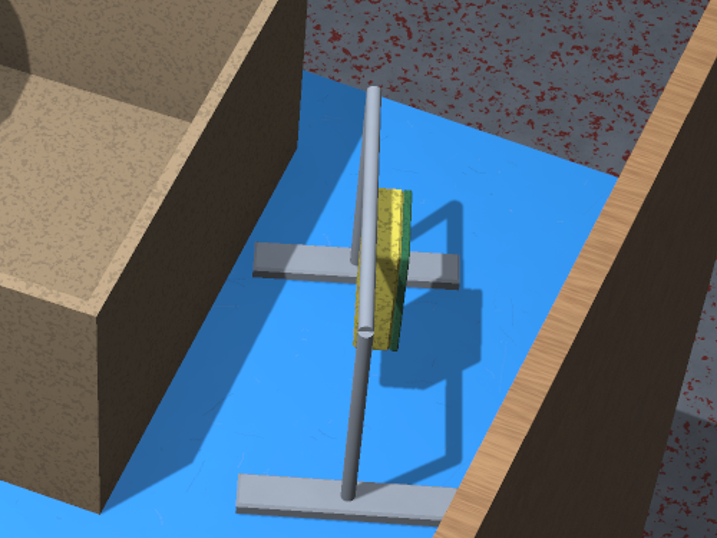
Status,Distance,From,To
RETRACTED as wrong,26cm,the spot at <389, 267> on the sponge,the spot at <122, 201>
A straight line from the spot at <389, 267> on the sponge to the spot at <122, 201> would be 32cm long.
